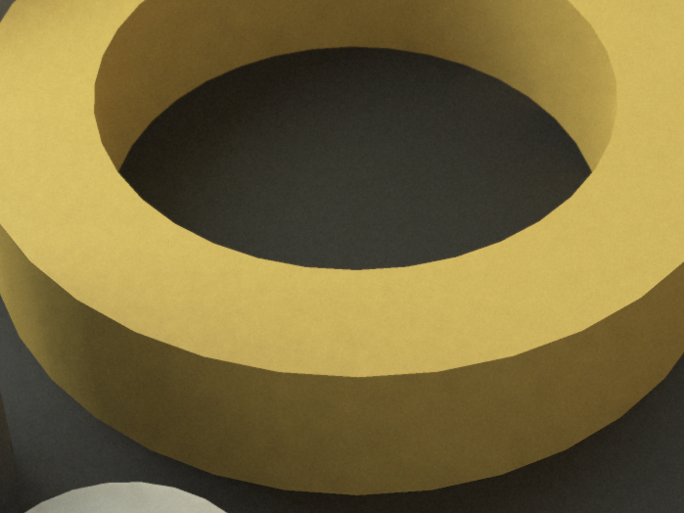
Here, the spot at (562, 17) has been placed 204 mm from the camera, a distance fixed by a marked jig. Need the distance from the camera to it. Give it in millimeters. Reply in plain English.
It's 204 mm away.

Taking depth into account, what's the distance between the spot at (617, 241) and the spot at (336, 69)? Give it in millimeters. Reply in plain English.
I get 59 mm.

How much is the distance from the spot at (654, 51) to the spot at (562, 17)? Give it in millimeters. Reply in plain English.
14 mm

